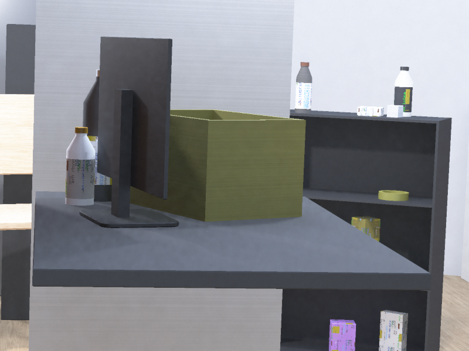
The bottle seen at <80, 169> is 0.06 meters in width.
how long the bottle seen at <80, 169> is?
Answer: 0.17 meters end to end.
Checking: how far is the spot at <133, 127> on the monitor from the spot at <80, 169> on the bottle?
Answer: I get 0.29 meters.
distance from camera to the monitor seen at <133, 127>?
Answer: It's 2.58 meters away.
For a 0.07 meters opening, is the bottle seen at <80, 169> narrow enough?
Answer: Yes.
